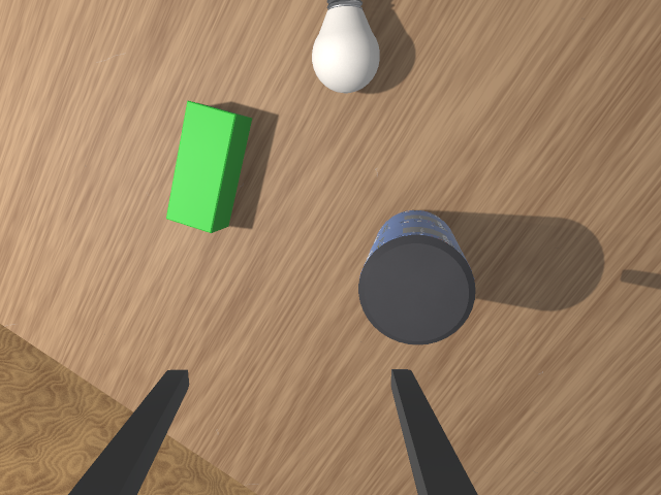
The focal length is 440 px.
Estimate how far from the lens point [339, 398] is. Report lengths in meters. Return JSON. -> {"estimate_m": 0.406}
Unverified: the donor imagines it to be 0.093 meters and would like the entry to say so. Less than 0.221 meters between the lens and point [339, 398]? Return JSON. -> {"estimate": false}
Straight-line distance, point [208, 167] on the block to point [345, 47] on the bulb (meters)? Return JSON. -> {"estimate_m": 0.137}
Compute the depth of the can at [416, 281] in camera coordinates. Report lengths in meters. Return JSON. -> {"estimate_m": 0.246}
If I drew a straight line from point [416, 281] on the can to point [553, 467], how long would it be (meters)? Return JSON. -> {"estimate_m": 0.265}
